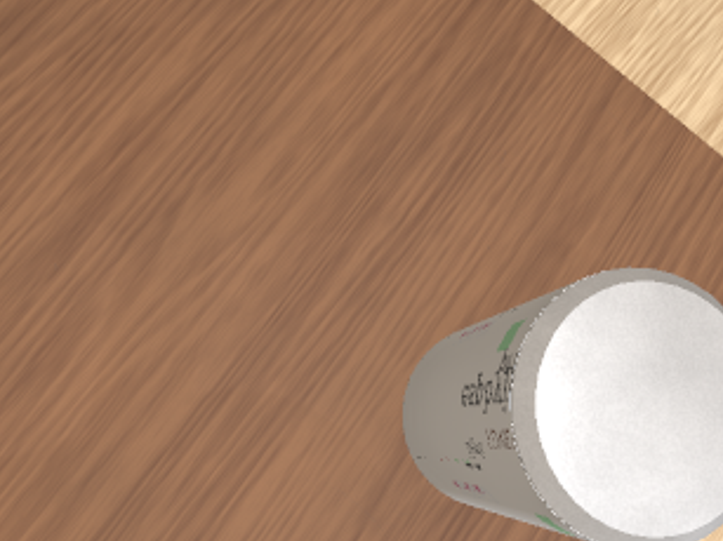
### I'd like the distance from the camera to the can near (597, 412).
17.2 centimeters

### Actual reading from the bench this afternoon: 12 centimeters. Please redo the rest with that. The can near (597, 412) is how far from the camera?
12 centimeters

